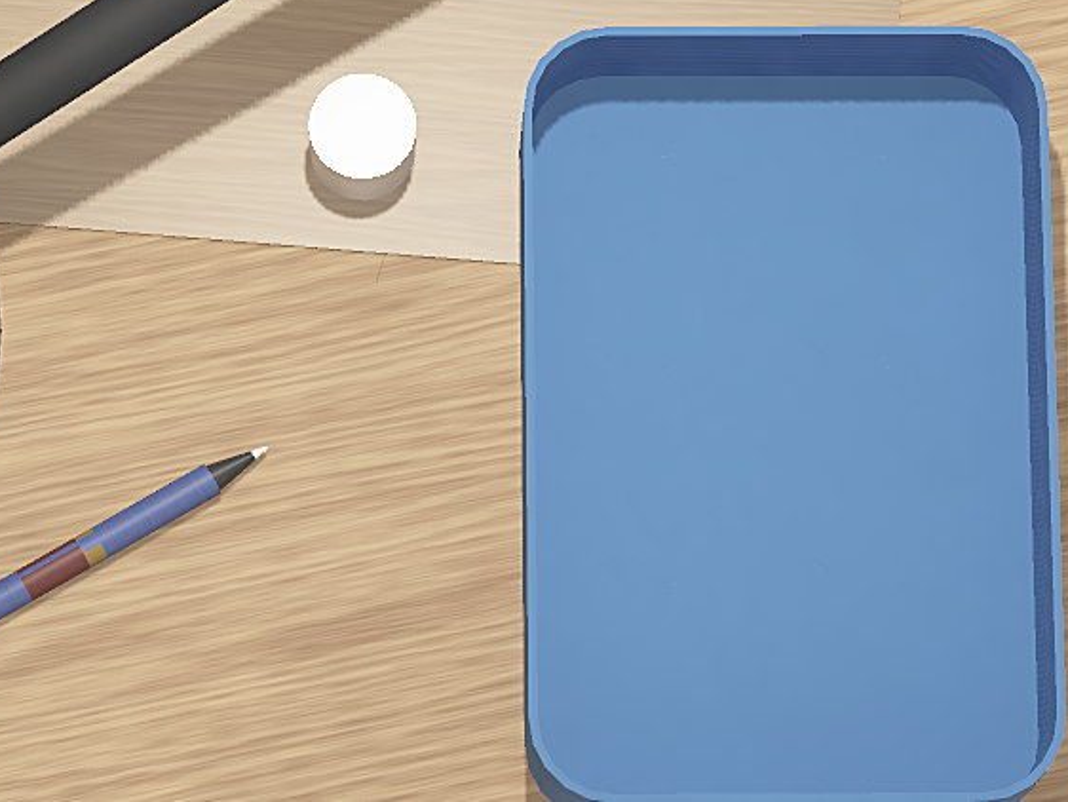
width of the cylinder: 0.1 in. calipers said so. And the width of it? Roughly 0.1 feet. The 0.1 in figure must have the wrong number or unit.
